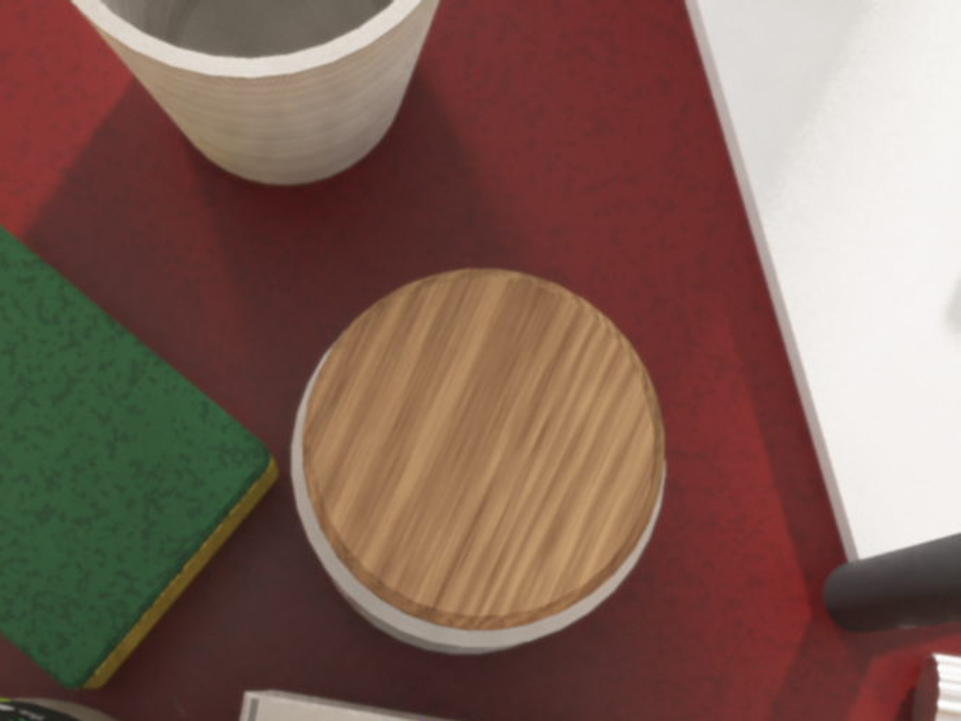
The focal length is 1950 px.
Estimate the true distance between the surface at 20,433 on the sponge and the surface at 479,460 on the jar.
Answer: About 0.107m.
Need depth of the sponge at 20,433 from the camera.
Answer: Approximately 0.376m.
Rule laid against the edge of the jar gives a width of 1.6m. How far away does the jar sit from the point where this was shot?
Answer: The jar sits about 0.311m away.
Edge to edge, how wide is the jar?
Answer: It looks closer to 0.063m, so I'd double-check that 1.6m.
